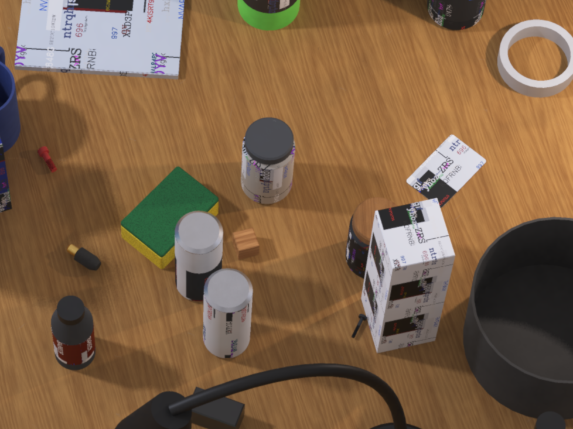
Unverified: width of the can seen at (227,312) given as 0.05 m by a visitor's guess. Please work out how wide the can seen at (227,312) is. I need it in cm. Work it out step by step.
Distance from the camera ≈ 255.0 cm
Opposite edges: (203, 312), (251, 314)
Apparent span = √((251 - 203)² + (314 - 312)²) = 48 px
Focal length ≈ 2340 px
Physical span = distance from the camera · apparent span / focal length = 255.0 · 48 / 2340 = 5.2 cm
